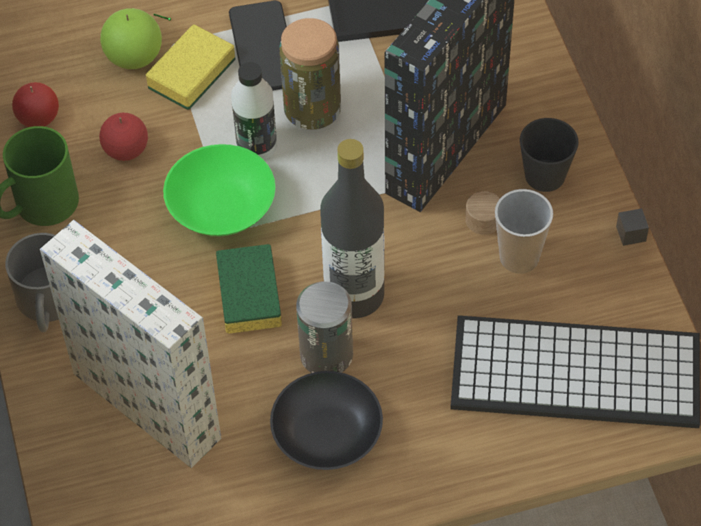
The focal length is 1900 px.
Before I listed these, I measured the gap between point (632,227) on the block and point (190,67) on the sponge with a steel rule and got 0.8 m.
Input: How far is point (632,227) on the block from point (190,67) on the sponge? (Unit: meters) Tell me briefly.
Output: 0.8 m, as you mentioned.
